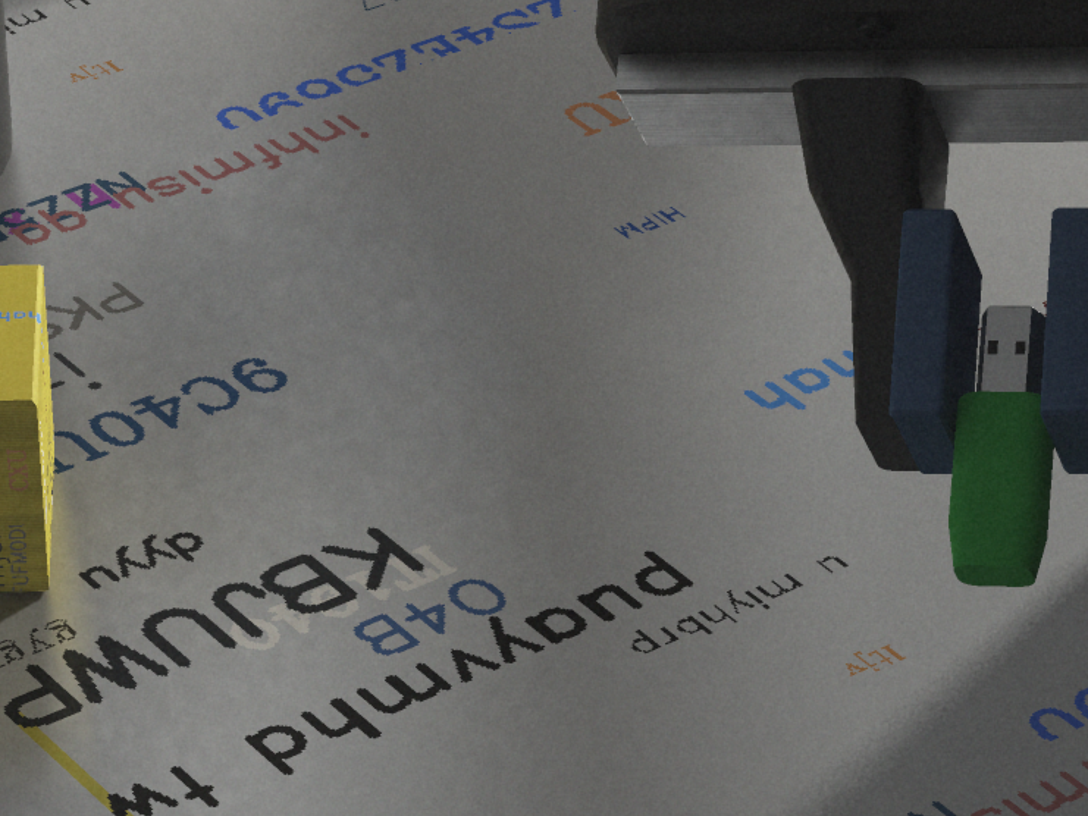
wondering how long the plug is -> 36 millimeters
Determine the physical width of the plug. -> 12 millimeters
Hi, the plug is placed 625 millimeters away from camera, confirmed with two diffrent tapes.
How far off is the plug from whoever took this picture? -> 625 millimeters
